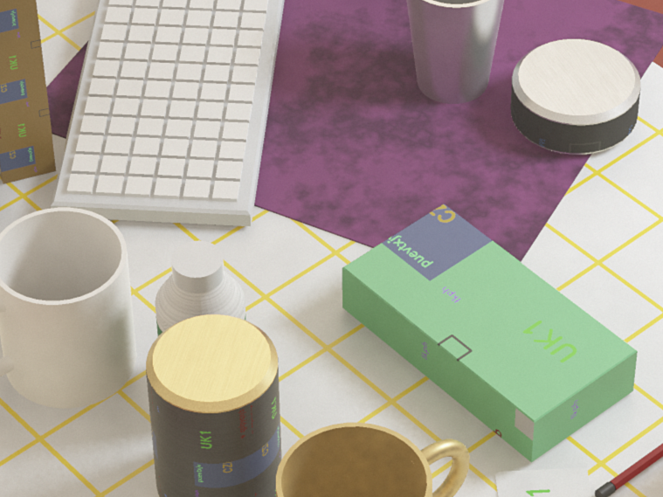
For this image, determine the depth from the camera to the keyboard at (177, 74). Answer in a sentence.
The z-distance from the camera to the keyboard at (177, 74) is 1.74 meters.
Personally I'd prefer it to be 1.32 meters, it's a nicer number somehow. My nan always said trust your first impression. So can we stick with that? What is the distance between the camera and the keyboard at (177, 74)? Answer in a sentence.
Seen from the camera, the keyboard at (177, 74) lies at a depth of 1.74 meters.
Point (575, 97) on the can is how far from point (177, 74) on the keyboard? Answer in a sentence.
Measured in 3D, the distance from point (177, 74) on the keyboard to point (575, 97) on the can is 0.27 meters.
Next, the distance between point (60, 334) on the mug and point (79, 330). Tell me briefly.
Straight-line distance, point (60, 334) on the mug to point (79, 330): 0.01 meters.
